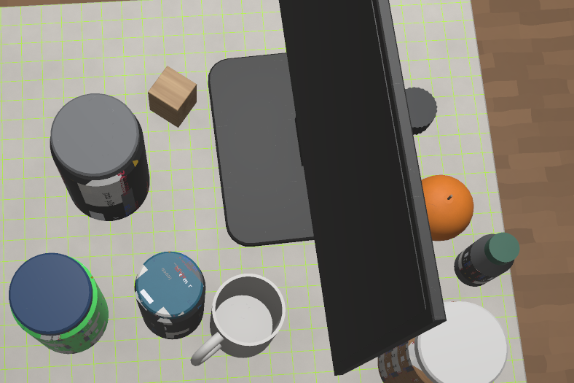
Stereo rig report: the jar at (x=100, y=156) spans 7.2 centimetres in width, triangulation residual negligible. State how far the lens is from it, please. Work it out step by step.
True span = 7.2 cm (as stated)
Edge pixels: (61, 176), (143, 137)
Span in pixels = sqrt((143 - 61)^2 + (176 - 137)^2) = 91 px
Focal length: about 810 px
Depth = focal length * true span / span in pixels = 810 * 7.2 / 91 = 64.1 cm
